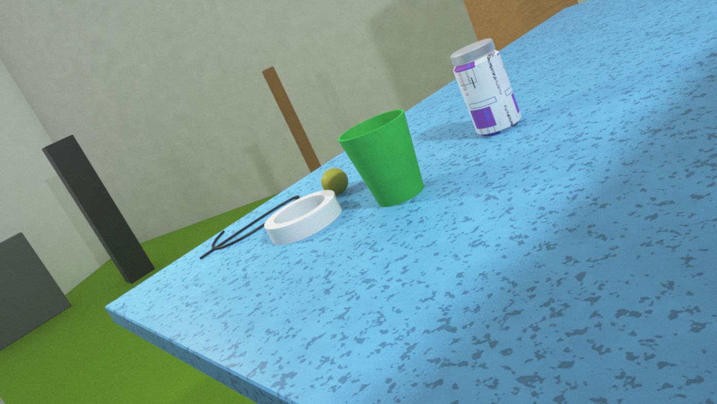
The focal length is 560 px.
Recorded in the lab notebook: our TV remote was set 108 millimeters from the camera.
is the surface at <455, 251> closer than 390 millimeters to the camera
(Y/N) N.
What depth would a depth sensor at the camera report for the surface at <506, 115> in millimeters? About 744 millimeters.
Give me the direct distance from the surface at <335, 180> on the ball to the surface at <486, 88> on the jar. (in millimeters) About 242 millimeters.
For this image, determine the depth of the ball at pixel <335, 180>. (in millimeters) About 799 millimeters.
